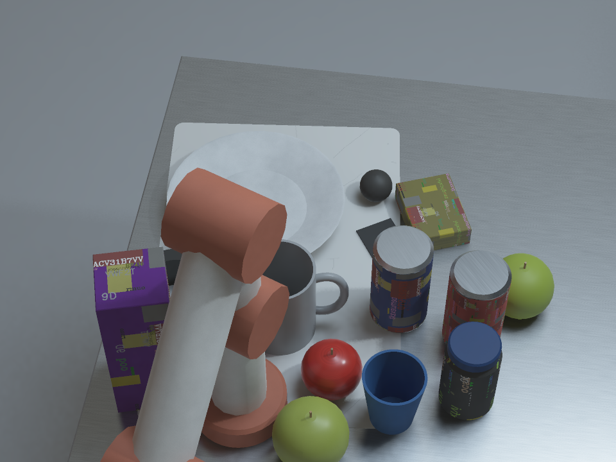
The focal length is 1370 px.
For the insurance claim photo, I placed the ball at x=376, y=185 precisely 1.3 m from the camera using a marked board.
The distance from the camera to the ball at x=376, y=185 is 1.3 m.
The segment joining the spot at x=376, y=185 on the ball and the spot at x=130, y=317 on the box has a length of 0.3 m.
